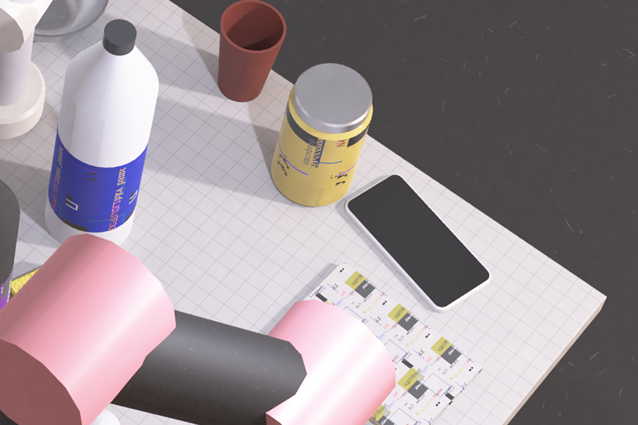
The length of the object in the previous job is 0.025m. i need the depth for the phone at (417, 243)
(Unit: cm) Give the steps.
True span ≈ 15.5 cm
Edges: (368, 188), (467, 297)
Apparent span = √((467 − 368)² + (297 − 188)²) = 147 px
Focal length ≈ 2960 px
Distance from the camera = focal length × true span ÷ apparent span = 2960 × 15.5 ÷ 147 = 312.1 cm
